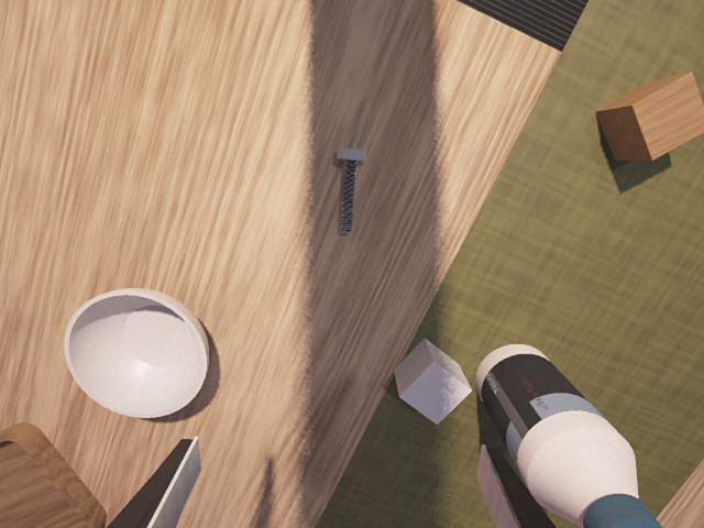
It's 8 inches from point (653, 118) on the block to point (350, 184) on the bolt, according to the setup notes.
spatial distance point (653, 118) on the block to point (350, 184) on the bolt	8 inches
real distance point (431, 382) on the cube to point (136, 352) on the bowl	10 inches
